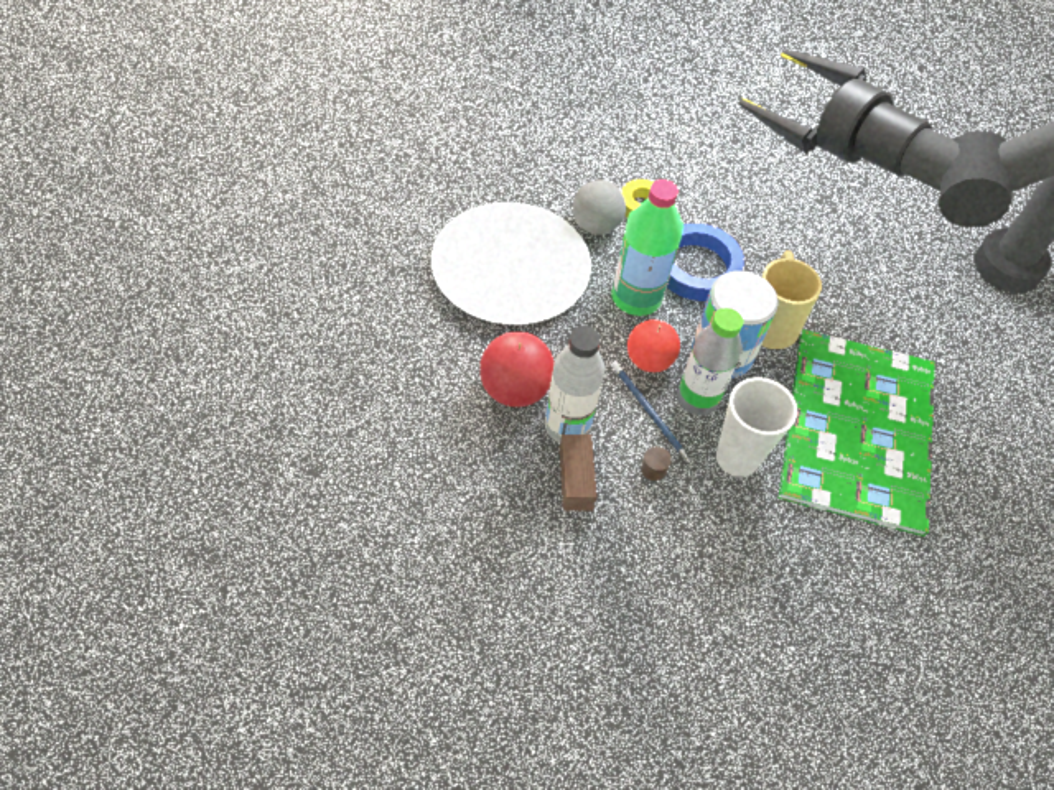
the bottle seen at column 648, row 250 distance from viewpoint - 109.2 cm.
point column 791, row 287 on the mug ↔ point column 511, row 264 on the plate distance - 33.7 cm.
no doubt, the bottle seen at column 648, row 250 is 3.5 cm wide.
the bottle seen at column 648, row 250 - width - 3.5 cm.
